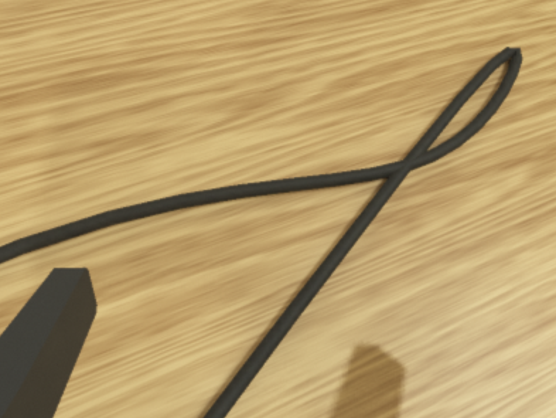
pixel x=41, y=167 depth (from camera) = 0.17 m
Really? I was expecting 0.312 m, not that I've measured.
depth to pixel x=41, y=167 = 0.17 m
